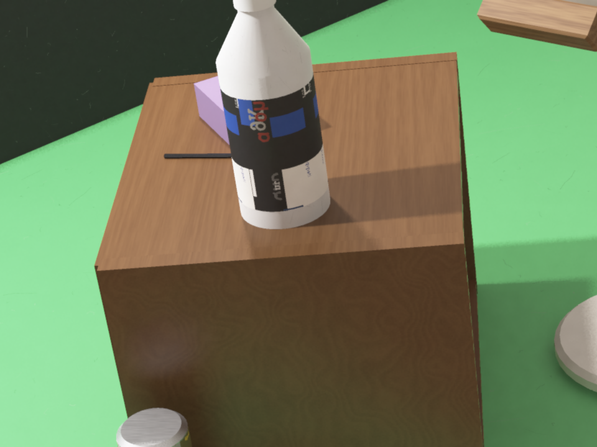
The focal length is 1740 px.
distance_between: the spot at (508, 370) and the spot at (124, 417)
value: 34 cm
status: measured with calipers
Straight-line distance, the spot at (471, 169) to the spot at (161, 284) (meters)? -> about 0.63 m
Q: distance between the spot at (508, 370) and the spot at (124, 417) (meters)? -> 0.34 m
